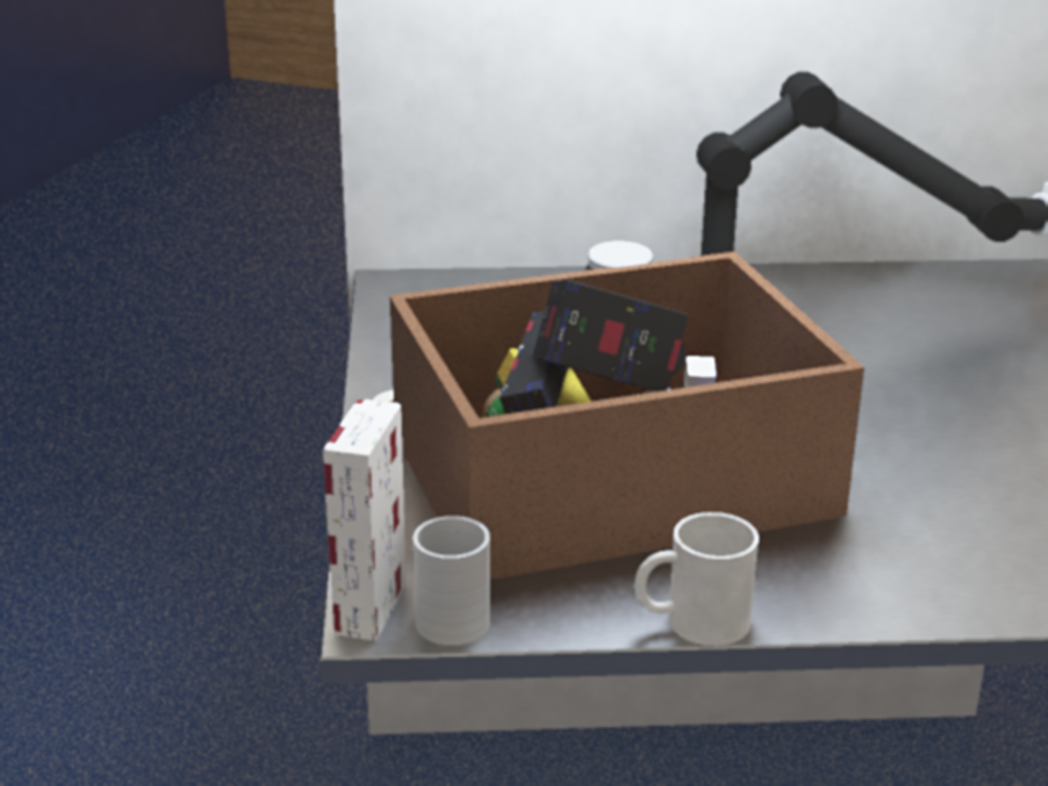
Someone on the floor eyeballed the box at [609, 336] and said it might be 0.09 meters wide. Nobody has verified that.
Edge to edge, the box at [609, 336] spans 0.08 meters.
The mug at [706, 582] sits 1.42 meters from the camera.
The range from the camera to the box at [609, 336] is 1.57 meters.
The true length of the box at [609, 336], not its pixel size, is 0.13 meters.
